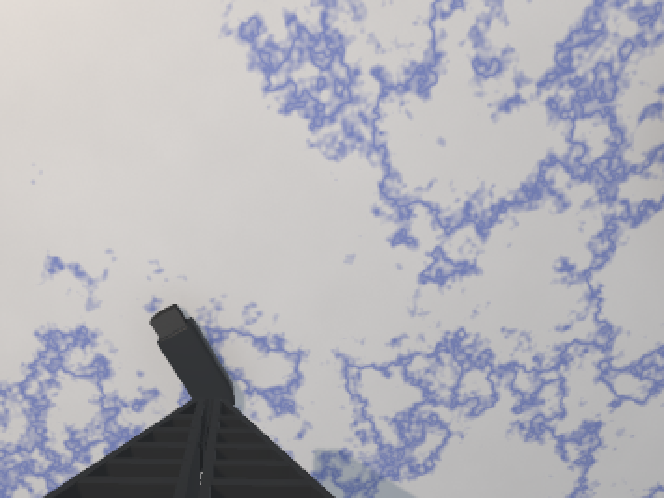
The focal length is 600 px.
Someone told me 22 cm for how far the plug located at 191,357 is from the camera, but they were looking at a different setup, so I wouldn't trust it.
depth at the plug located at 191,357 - 22.5 cm.
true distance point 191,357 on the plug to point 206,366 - 0.7 cm.
